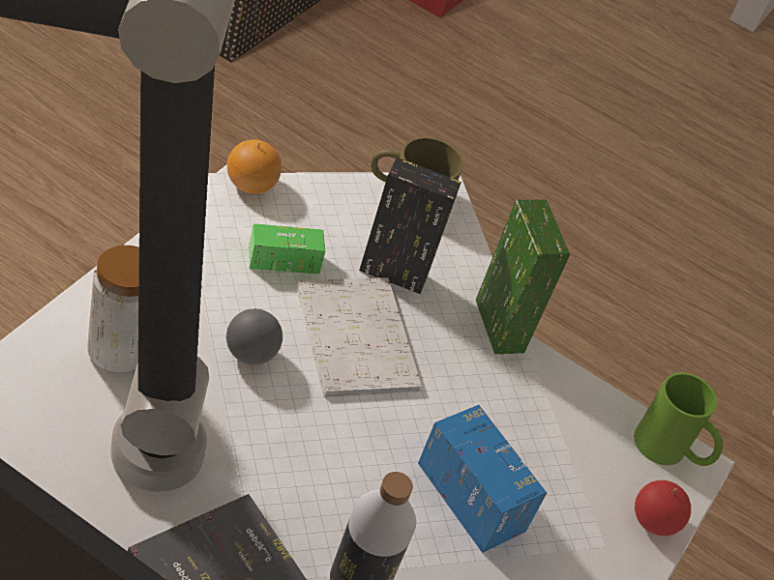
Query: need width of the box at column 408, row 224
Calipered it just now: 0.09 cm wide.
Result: 0.09 cm can't be right. It looks like about 0.09 m.
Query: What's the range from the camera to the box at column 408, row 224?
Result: approximately 1.63 m
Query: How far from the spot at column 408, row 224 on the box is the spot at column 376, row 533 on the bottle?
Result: approximately 0.48 m
